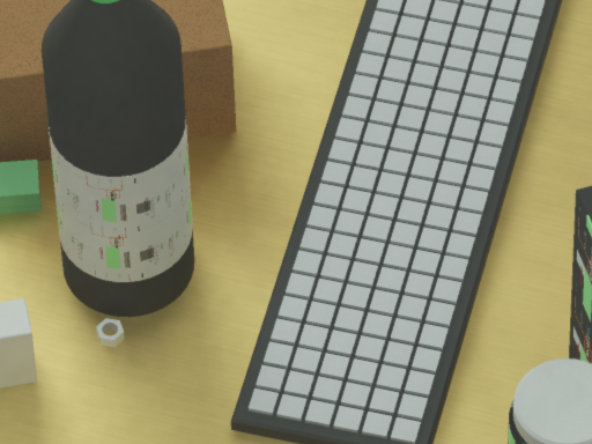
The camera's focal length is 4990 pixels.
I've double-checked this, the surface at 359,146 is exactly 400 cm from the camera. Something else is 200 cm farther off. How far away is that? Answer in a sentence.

That would be 600 cm.

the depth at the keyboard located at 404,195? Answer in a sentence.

Relative to the camera, the keyboard located at 404,195 sits at a depth of 397 cm.

